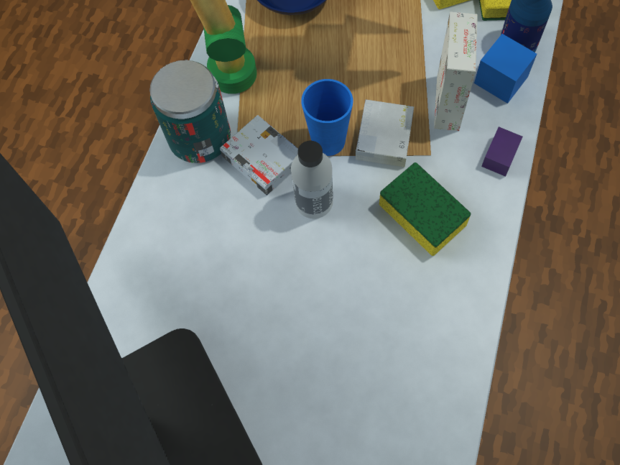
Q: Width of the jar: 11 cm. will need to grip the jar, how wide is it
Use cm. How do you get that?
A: Actual size ≈ 11.0 cm, as given
So the width is 11.0 cm.
